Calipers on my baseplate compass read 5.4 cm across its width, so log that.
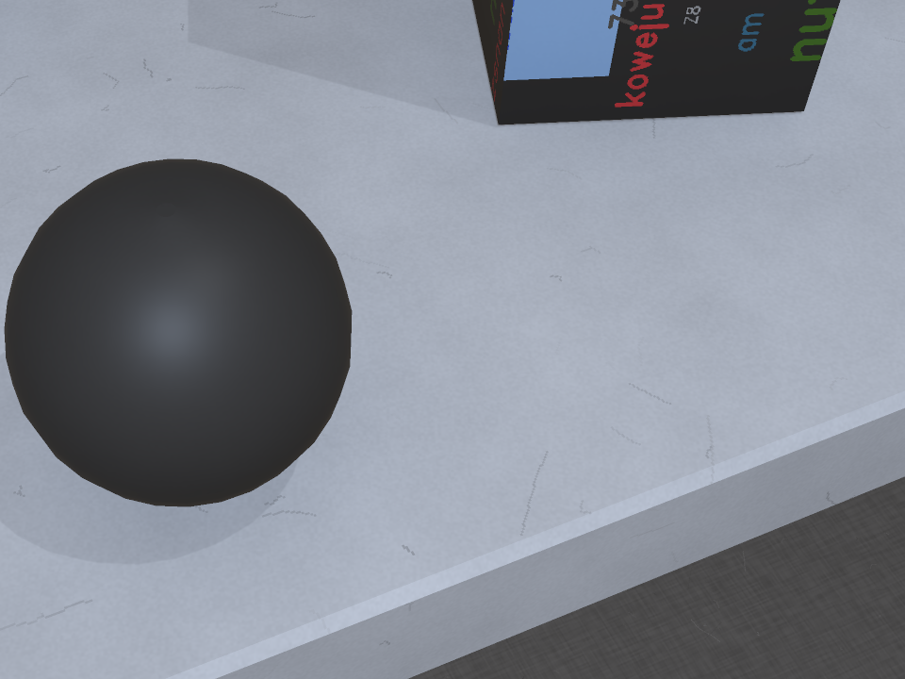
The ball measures 5.1 cm across.
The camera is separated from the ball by 19.9 cm.
